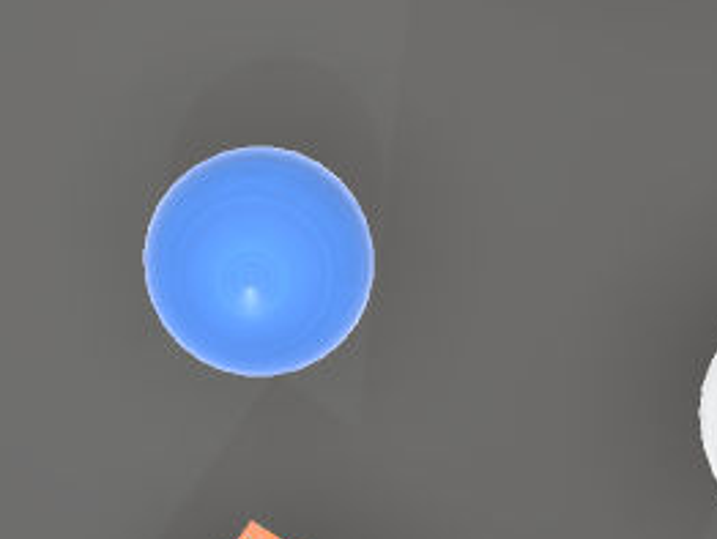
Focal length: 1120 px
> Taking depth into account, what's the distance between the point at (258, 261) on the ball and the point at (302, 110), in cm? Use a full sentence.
Between the point at (258, 261) on the ball and the point at (302, 110), the distance is 6.5 centimetres.
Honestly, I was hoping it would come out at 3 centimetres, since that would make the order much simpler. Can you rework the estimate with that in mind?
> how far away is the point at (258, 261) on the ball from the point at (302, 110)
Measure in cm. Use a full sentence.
The direct distance between the point at (258, 261) on the ball and the point at (302, 110) works out to 6.5 centimetres.
